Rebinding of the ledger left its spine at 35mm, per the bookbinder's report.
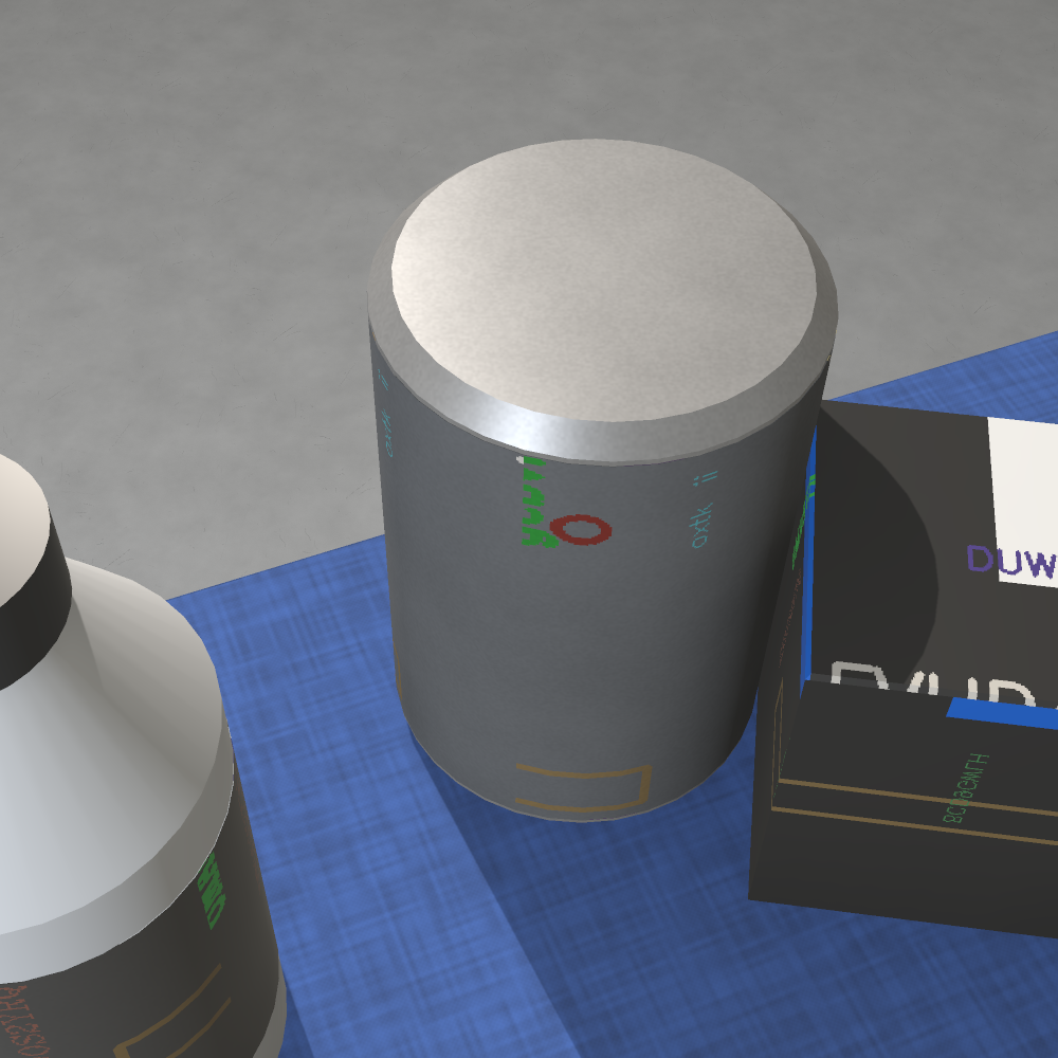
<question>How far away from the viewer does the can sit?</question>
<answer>~234mm</answer>
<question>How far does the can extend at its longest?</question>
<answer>~125mm</answer>
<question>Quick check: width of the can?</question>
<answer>~71mm</answer>
